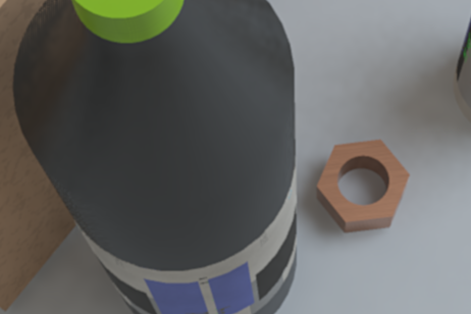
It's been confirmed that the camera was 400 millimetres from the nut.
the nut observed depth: 400 millimetres.
